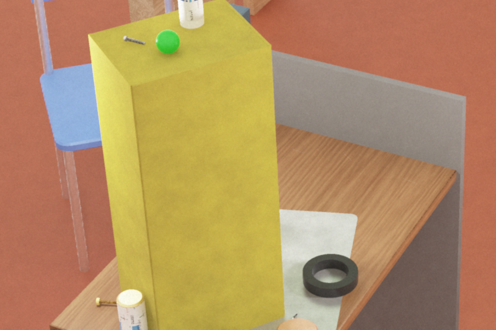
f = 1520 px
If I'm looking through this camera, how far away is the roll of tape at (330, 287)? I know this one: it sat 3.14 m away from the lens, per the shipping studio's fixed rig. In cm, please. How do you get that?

Distance ~ 314.0 cm (given)
No estimate is needed, so the answer is 314.0 cm.
